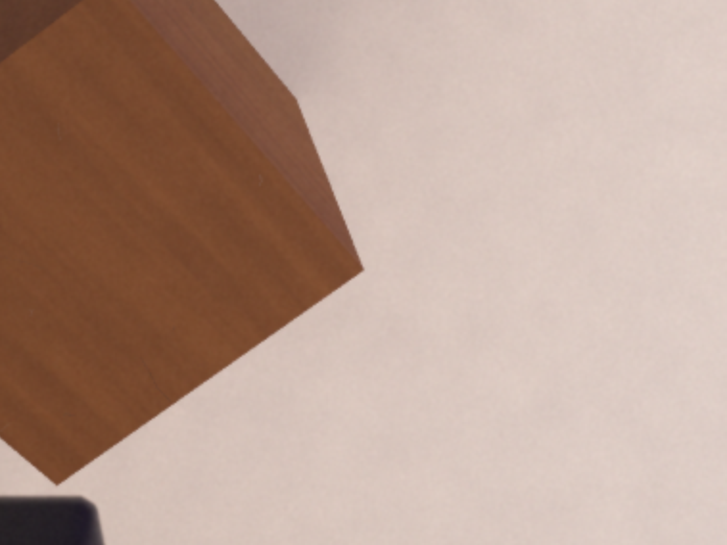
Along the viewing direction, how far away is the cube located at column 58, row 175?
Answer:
8.1 inches
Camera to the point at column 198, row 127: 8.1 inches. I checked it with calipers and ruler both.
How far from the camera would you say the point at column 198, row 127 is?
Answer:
8.1 inches
